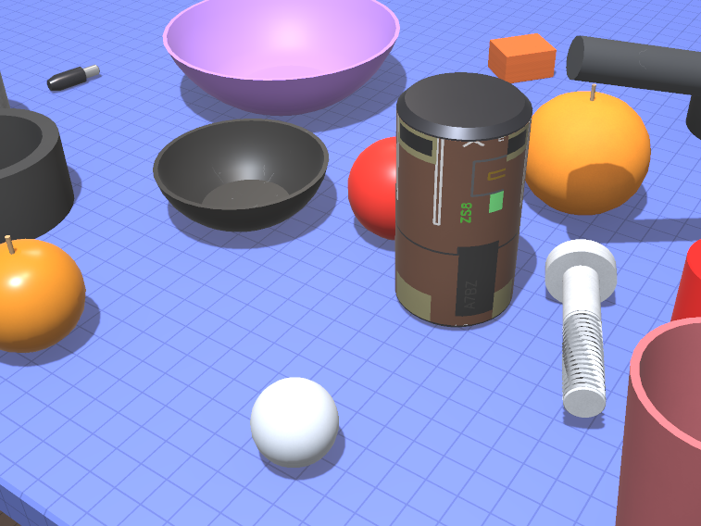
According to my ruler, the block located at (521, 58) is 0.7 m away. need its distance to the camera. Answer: The range from the camera to the block located at (521, 58) is 0.7 m.
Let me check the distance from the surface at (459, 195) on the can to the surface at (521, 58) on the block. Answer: Straight-line distance, the surface at (459, 195) on the can to the surface at (521, 58) on the block: 0.314 m.
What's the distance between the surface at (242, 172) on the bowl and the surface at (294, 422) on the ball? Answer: In the real scene, the surface at (242, 172) on the bowl and the surface at (294, 422) on the ball are separated by 0.254 m, point to point.
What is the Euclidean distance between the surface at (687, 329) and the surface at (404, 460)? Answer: Measured point to point, the surface at (687, 329) and the surface at (404, 460) are 0.151 m apart.
